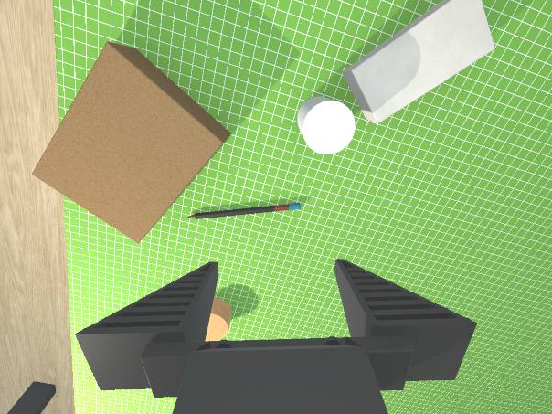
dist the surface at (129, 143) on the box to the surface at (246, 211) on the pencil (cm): 13
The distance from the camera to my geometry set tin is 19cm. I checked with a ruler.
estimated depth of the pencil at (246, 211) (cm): 29
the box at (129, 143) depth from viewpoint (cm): 22
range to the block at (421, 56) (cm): 20
